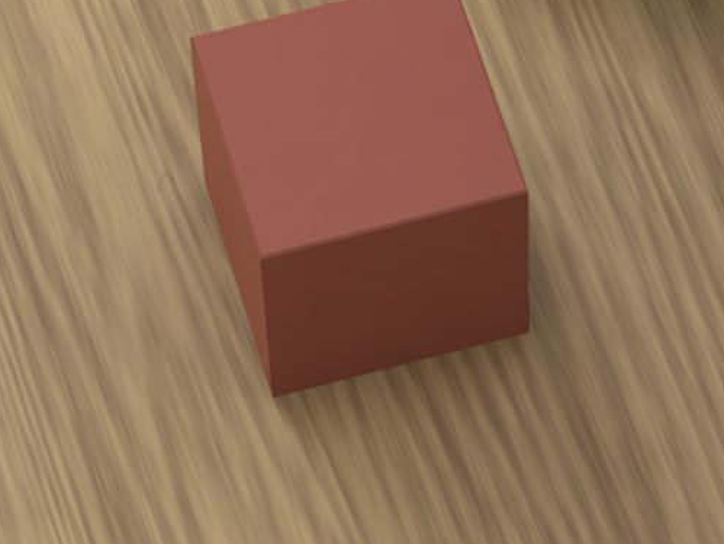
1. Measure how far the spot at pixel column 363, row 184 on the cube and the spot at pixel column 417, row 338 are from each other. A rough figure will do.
~4 centimetres
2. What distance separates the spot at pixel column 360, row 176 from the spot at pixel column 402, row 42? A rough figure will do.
~3 centimetres
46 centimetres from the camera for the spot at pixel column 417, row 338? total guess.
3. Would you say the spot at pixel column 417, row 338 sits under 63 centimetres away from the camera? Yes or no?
no
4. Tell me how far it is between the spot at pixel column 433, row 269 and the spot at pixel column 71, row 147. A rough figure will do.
~9 centimetres
